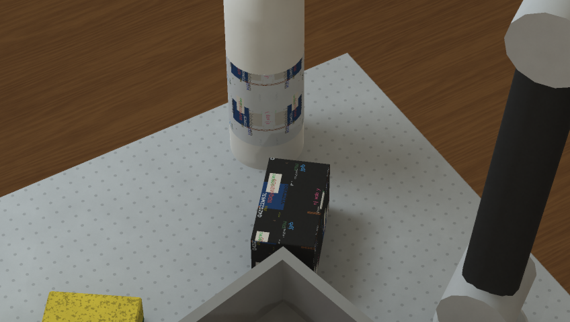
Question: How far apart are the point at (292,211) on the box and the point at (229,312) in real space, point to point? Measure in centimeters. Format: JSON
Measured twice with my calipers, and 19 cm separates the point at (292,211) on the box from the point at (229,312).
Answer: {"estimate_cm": 19}

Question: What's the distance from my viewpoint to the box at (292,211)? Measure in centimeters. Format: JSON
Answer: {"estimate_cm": 220.8}

